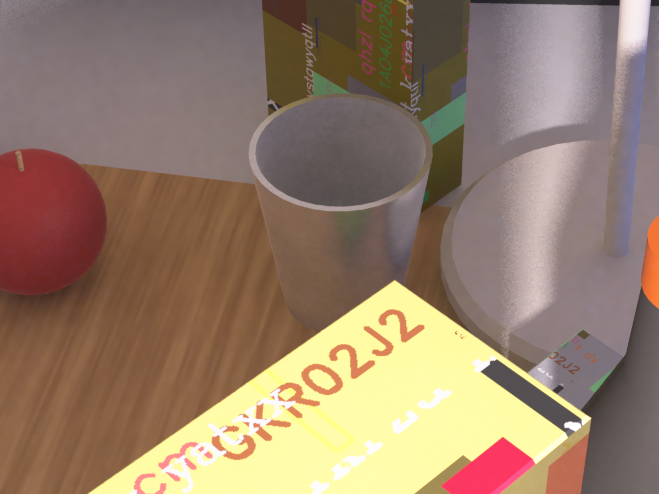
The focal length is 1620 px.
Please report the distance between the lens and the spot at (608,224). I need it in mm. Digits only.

739

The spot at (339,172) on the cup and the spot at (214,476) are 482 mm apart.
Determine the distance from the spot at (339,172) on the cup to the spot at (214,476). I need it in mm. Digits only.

482

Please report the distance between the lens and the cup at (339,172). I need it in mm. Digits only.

799

